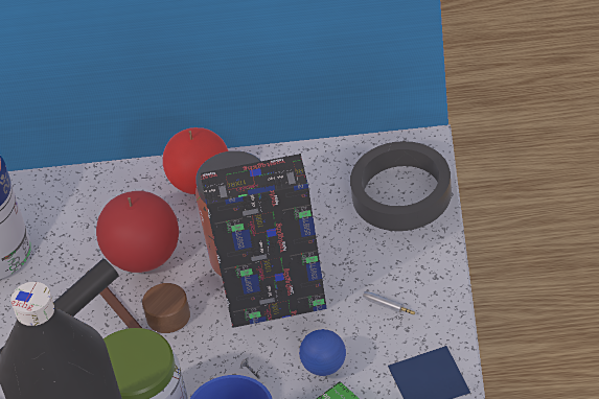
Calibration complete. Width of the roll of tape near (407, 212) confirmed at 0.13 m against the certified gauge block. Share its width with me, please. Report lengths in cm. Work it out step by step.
Actual size = 13.0 cm (your figure)
Answer: 13.0 cm
